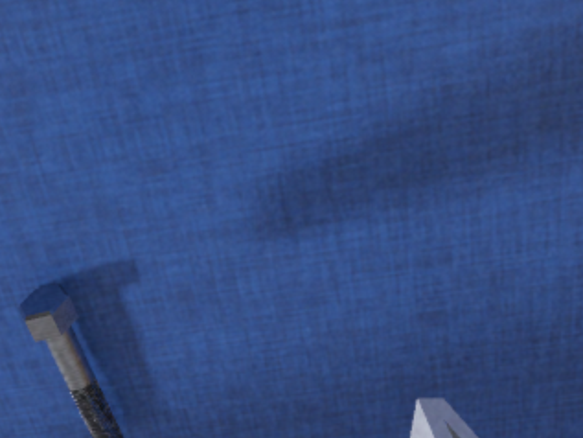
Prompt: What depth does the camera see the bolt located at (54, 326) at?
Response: The camera is 13 centimeters from the bolt located at (54, 326).

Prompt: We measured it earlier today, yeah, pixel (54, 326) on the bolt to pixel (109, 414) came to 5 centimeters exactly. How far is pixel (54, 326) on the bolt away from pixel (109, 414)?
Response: Based on your figure, 5 centimeters.

